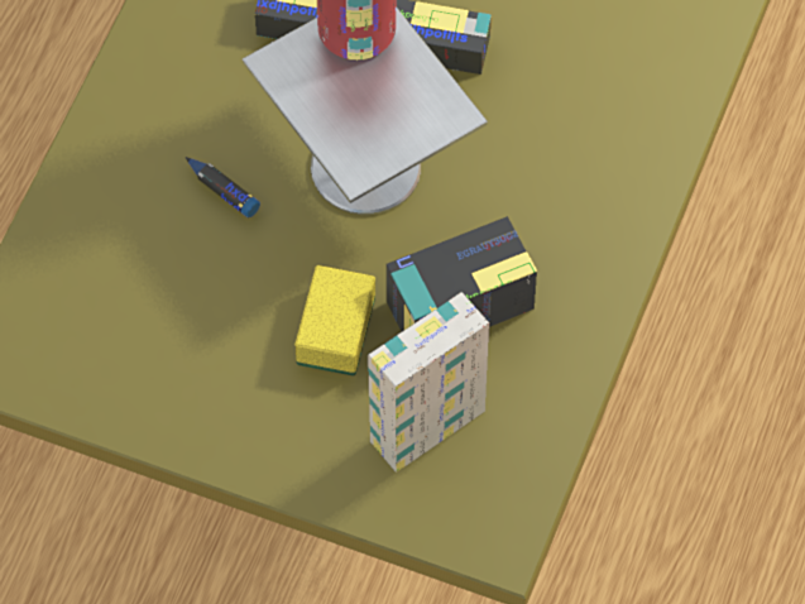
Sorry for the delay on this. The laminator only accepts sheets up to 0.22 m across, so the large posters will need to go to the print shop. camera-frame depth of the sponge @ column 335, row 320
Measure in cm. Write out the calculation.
Actual size ≈ 9.2 cm
Edges: (323, 369), (347, 271)
Size in pixels = √((347 - 323)² + (369 - 271)²) = 101 px
Focal length ≈ 3250 px
Distance from the camera = focal length × actual size / size in pixels = 3250 × 9.2 / 101 = 296.0 cm
